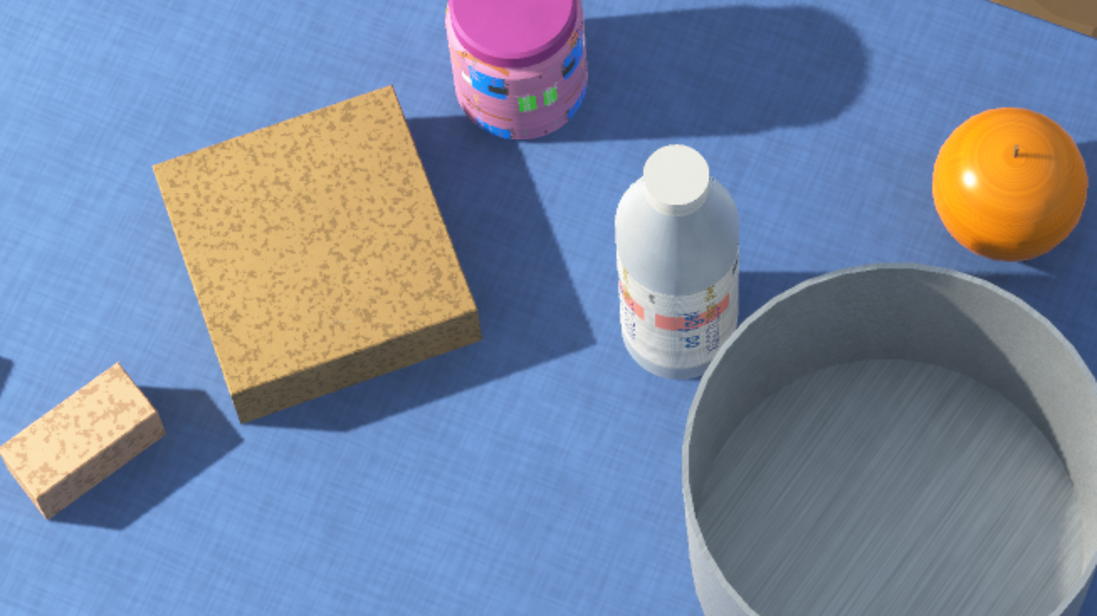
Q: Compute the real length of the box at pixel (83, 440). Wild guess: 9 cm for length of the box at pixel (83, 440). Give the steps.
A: Distance ≈ 180.1 cm
Edges: (20, 486), (144, 396)
Size in the image = √((144 - 20)² + (486 - 396)²) = 153 px
Focal length ≈ 3720 px
True size = distance · size in the image / focal length = 180.1 · 153 / 3720 = 7.4 cm
